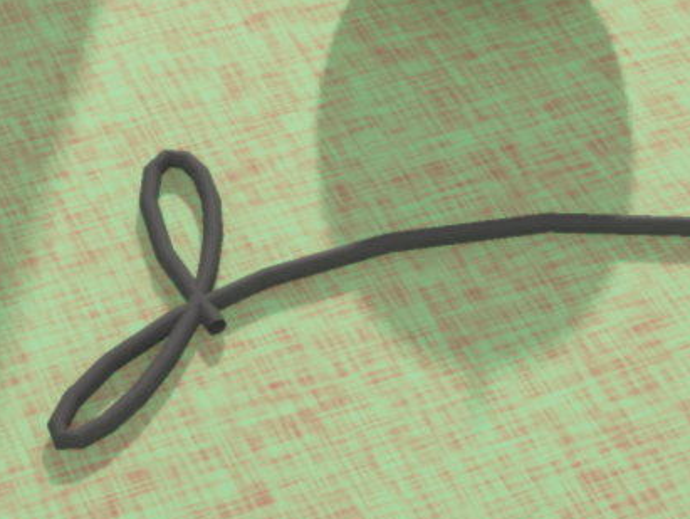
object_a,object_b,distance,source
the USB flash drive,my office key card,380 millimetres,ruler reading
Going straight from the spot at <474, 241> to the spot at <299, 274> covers 42 millimetres.
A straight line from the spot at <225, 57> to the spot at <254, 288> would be 85 millimetres long.
